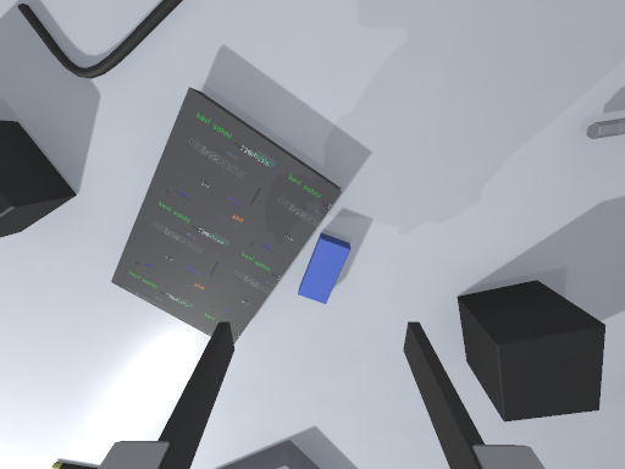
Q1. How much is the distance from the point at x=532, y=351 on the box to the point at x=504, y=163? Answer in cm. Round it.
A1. Roughly 12 centimetres in a straight line.

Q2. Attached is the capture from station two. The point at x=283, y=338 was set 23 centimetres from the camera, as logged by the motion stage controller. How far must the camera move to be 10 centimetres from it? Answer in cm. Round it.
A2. Going by the figure you gave, it's 13 centimetres.

